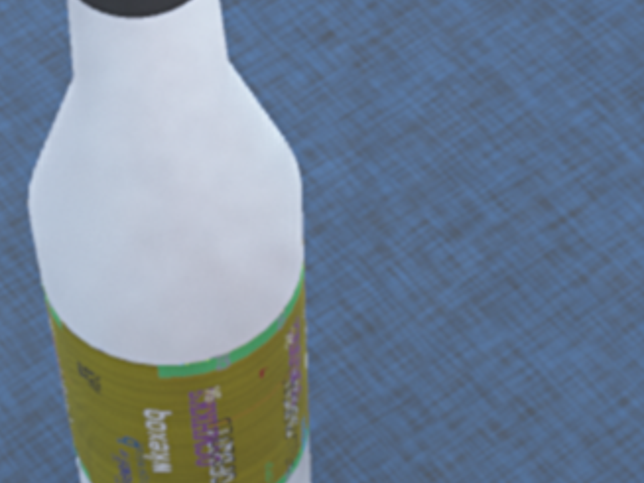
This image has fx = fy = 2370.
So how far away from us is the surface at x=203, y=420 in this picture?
The camera sees the surface at x=203, y=420 at a depth of 54.3 centimeters.

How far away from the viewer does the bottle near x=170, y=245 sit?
The bottle near x=170, y=245 is at a depth of 49.5 centimeters.

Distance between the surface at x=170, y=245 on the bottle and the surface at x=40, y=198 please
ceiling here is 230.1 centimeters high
The direct distance between the surface at x=170, y=245 on the bottle and the surface at x=40, y=198 works out to 3.4 centimeters.

